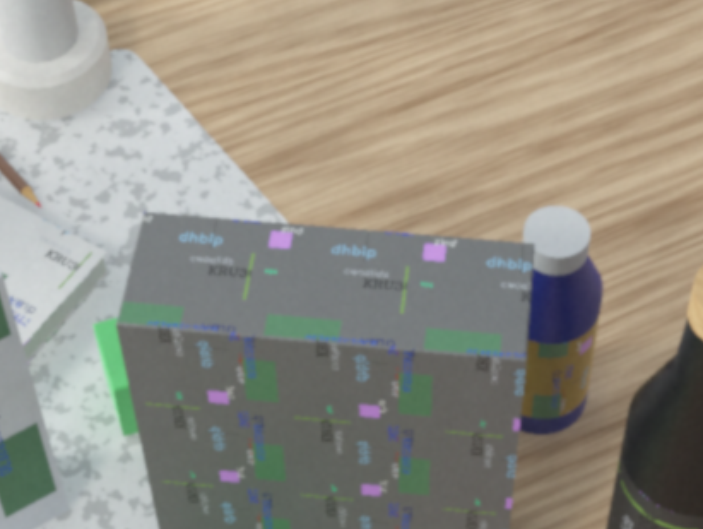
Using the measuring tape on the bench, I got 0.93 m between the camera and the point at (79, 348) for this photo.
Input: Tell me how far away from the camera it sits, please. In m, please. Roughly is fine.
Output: 0.93 m
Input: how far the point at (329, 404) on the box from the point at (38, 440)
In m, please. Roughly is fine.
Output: 0.17 m
